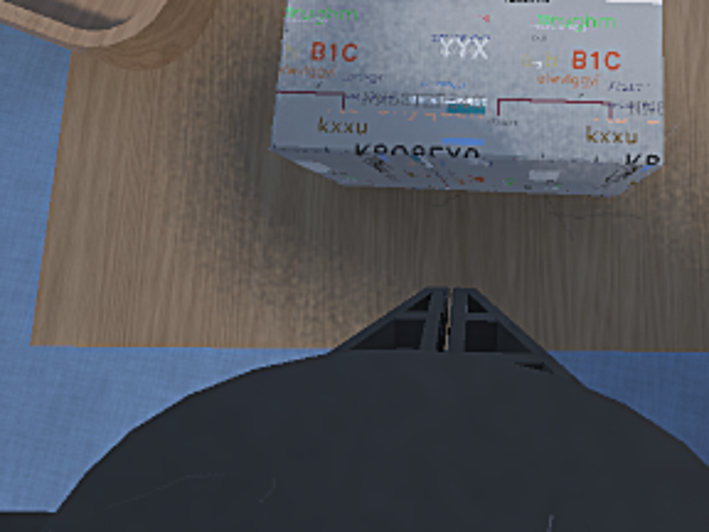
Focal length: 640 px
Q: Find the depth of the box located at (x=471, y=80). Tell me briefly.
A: Looks like 14.3 centimetres.
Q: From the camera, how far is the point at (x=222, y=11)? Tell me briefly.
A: Estimated at 23.1 centimetres.
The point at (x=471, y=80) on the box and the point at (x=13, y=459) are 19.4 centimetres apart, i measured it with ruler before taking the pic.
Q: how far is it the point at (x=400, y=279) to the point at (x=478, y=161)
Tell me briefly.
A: Straight line: 7.5 centimetres.
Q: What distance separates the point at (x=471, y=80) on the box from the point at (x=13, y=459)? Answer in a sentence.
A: I get 19.4 centimetres.
